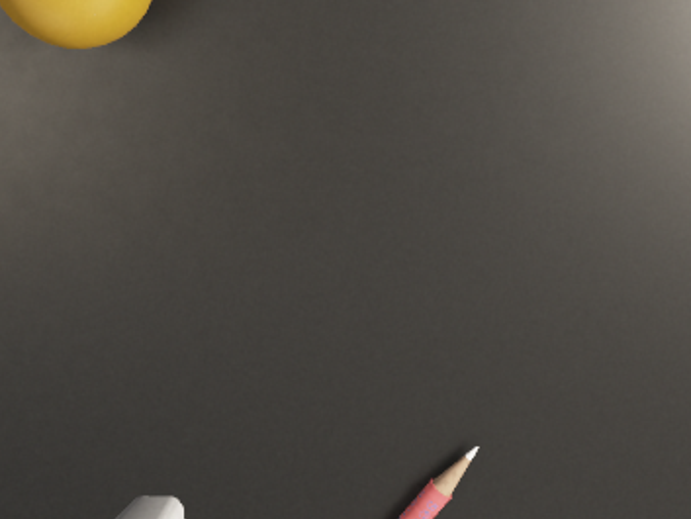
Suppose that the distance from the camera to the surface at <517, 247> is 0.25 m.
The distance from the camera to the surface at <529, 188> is 0.25 m.
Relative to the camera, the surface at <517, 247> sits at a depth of 0.25 m.
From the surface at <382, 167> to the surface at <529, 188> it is 0.04 m.
